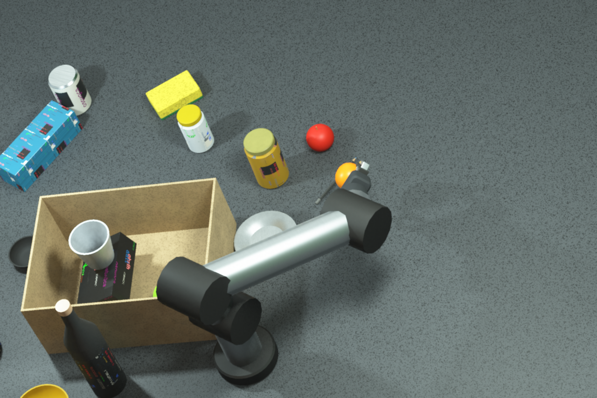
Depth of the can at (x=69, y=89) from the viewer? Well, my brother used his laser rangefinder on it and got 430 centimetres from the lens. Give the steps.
Distance ≈ 430.0 cm (given)
There's nothing to calculate: the depth is 430.0 cm.
